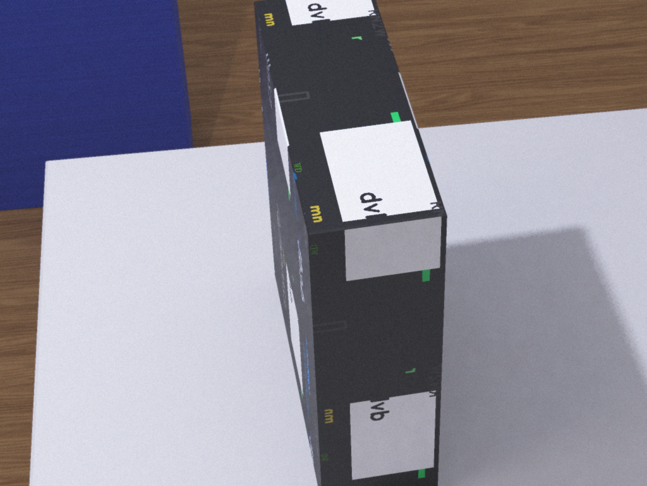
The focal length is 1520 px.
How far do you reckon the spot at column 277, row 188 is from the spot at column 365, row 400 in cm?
12.1
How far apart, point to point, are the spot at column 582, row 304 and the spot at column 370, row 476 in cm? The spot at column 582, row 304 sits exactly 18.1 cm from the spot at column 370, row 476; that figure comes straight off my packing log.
18.1
